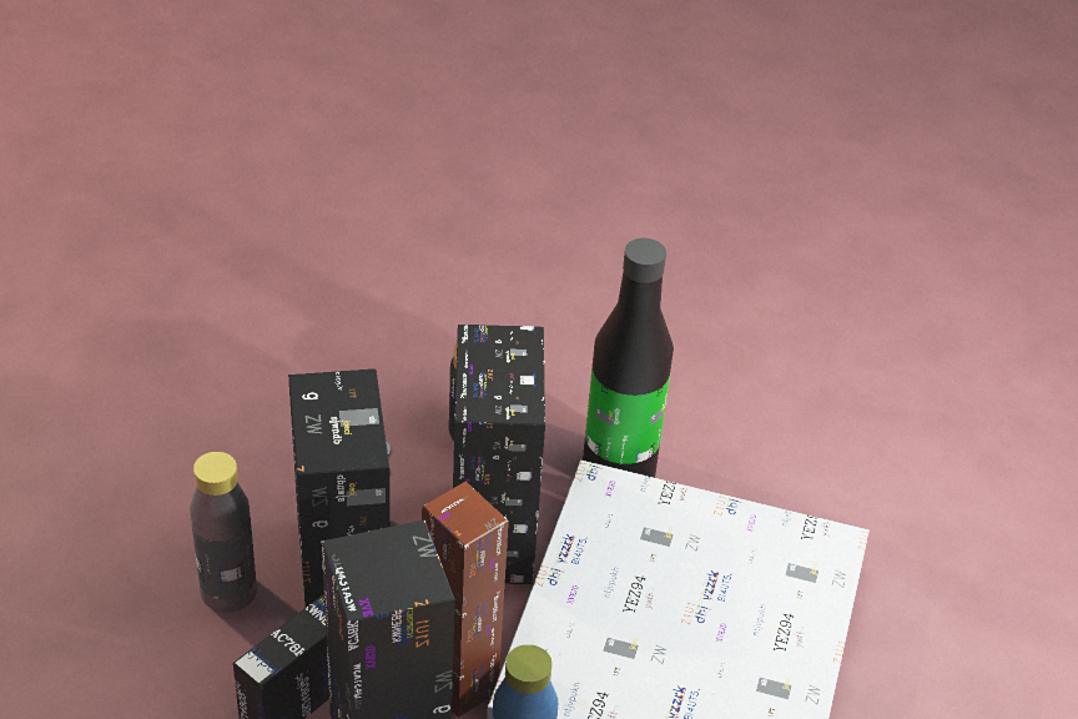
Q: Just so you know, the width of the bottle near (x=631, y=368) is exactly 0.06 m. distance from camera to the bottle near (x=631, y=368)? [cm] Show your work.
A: Physical size = 6.0 cm (given)
Opposite edges: (594, 350), (671, 360)
Apparent size = sqrt((671 - 594)^2 + (360 - 350)^2) = 78 px
Focal length: about 1820 px
Depth = focal length * physical size / apparent size = 1820 * 6.0 / 78 = 140.0 cm
